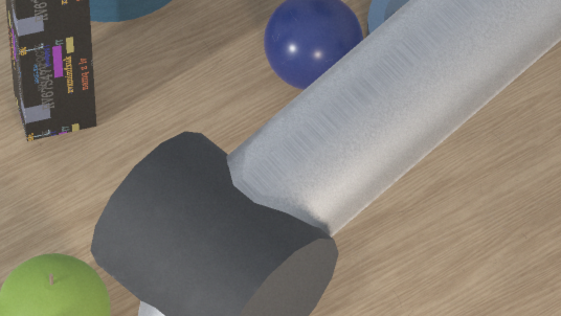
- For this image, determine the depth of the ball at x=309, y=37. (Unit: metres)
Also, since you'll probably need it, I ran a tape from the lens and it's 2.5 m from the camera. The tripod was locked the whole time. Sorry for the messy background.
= 2.5
